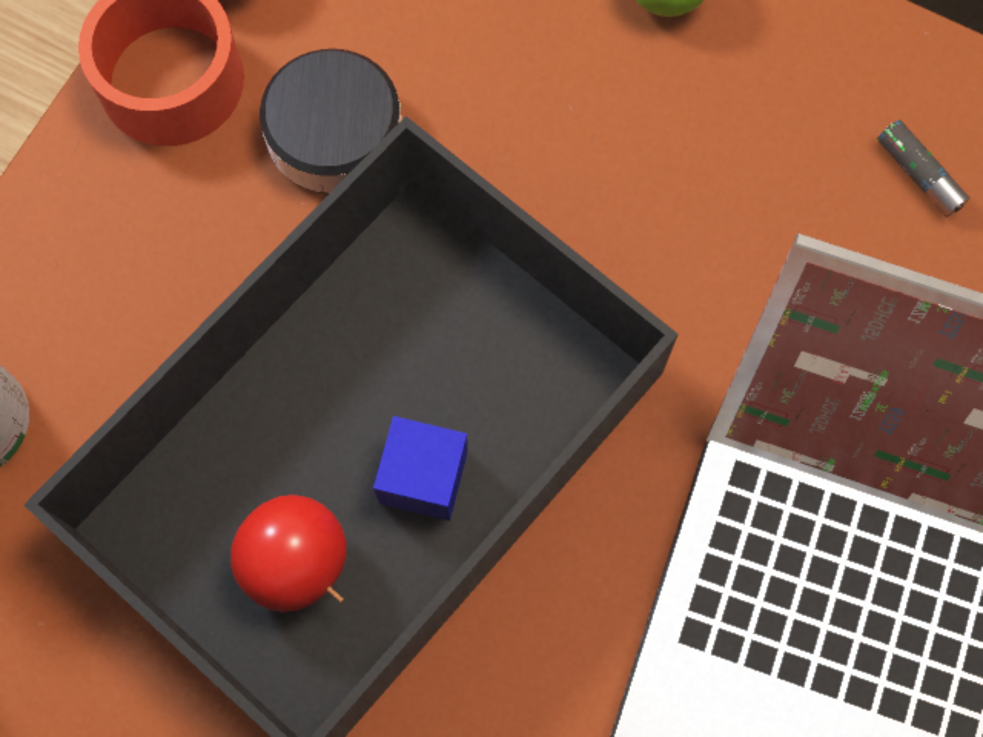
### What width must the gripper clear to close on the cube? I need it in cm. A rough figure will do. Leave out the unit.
4

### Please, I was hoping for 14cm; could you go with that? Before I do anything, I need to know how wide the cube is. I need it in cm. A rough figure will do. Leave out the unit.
4

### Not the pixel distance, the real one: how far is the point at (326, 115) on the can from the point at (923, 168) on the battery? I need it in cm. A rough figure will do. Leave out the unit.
36

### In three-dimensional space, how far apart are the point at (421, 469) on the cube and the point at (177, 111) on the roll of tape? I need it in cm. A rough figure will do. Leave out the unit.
27

